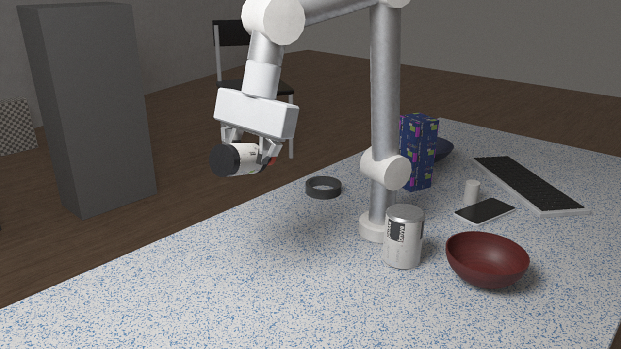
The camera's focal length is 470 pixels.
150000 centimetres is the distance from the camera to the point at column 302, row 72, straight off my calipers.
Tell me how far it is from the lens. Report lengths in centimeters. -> Roughly 568.5 centimetres. The 150000 centimetres figure must have the wrong number or unit.
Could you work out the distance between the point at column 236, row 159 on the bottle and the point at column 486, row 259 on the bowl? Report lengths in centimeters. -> 53.6 centimetres.
